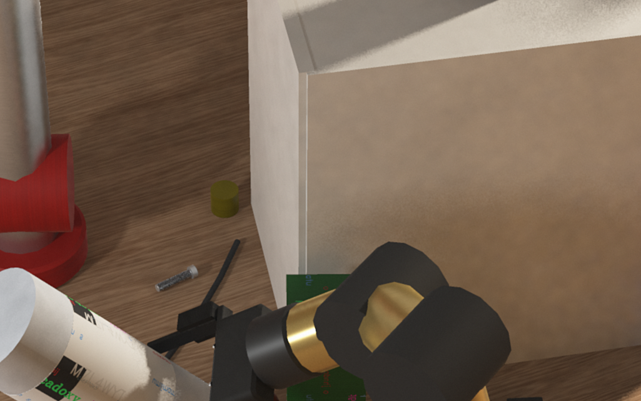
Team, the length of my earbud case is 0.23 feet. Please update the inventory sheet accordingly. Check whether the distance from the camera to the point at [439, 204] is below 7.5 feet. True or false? True
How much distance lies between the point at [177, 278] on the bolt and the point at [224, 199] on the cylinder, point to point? About 0.3 feet
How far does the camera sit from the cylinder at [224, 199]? About 7.3 feet
